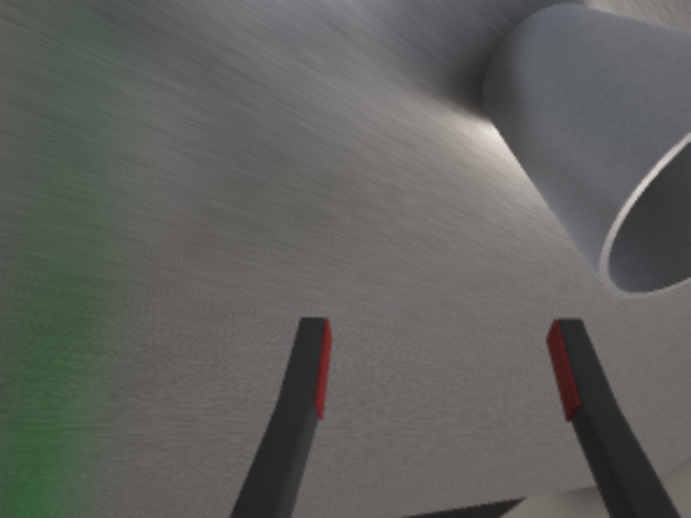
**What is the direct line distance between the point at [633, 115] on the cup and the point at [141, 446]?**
0.291m

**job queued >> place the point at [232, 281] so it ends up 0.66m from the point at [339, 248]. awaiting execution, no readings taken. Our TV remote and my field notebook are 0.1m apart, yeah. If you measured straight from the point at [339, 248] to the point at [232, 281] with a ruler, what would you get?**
0.05m

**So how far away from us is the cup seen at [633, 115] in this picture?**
0.115m

